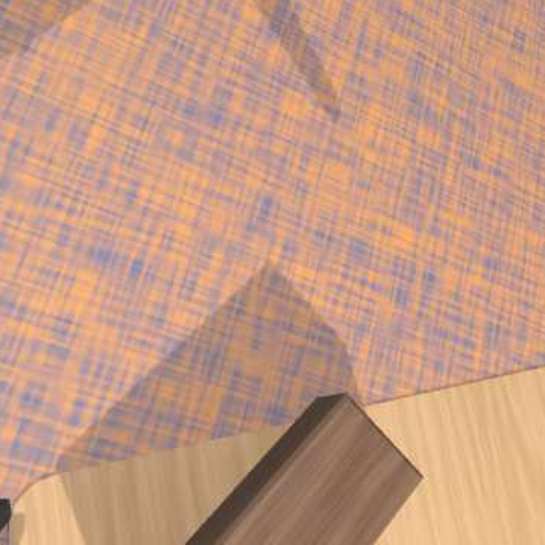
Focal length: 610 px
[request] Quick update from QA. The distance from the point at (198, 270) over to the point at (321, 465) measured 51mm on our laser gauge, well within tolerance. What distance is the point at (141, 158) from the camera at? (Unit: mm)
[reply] About 140mm
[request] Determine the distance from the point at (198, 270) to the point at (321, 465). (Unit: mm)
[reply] 51mm
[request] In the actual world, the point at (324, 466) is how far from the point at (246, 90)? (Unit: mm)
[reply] About 93mm
